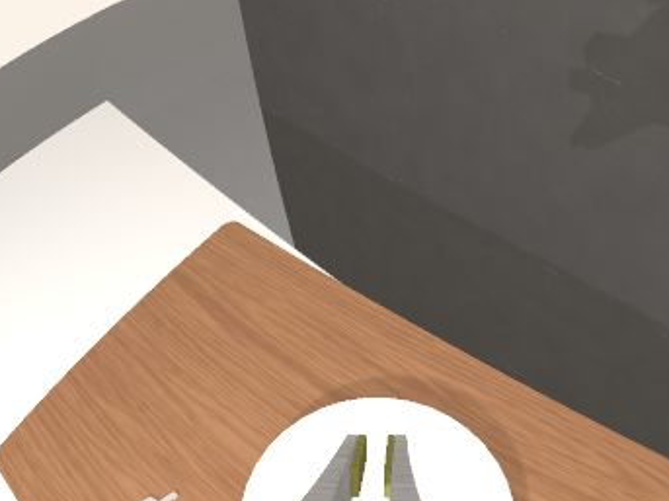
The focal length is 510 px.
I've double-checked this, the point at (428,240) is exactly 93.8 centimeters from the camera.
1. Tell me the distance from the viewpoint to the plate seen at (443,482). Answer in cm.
35.9 centimeters
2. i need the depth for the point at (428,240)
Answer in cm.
93.8 centimeters
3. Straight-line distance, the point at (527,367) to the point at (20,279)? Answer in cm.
89.7 centimeters
